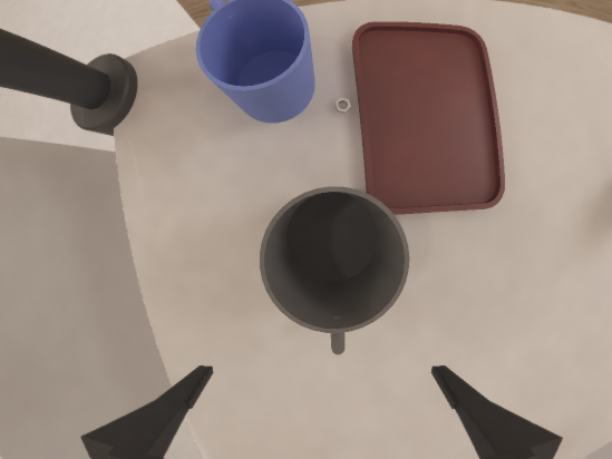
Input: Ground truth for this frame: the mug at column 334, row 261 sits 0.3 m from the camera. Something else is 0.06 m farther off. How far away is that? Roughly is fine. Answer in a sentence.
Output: That would be 0.36 m.
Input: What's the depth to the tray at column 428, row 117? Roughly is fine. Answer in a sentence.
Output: Seen from the camera, the tray at column 428, row 117 lies at a depth of 0.28 m.
